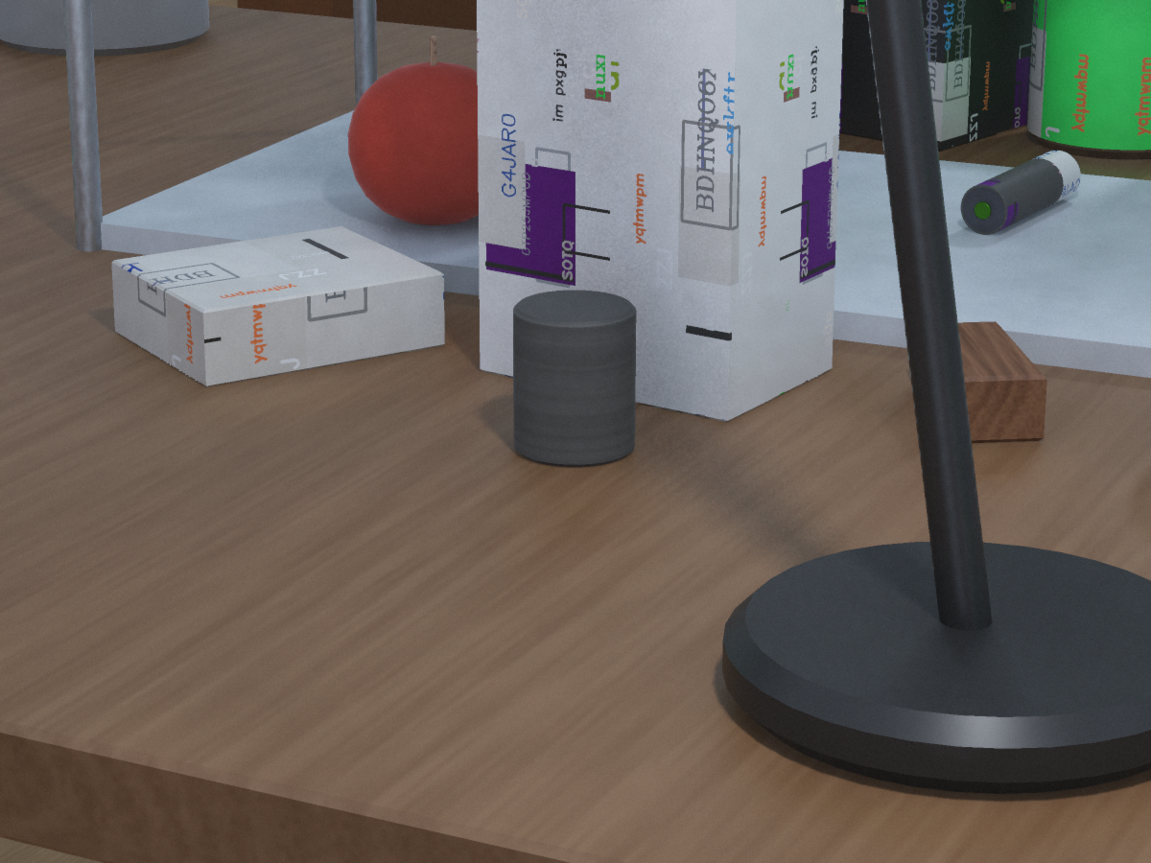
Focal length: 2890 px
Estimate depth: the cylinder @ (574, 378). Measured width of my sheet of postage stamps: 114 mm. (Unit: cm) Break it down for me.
True size ≈ 3.5 cm
Opposite edges: (513, 378), (635, 378)
Apparent size = 635 − 513 = 122 px
Depth = focal length × true size / apparent size = 2890 × 3.5 / 122 = 82.9 cm
